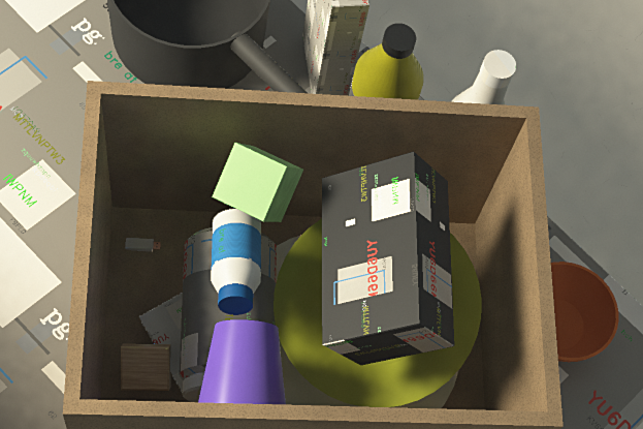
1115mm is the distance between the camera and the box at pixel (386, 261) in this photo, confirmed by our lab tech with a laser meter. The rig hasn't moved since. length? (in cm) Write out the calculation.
Depth: about 111.5 cm (as stated)
Opposite edges: (380, 162), (389, 359)
Size in pixels = sqrt((389 - 380)^2 + (359 - 162)^2) = 197 px
Focal length: about 1280 px
Real size = depth * size in pixels / focal length = 111.5 * 197 / 1280 = 17.2 cm
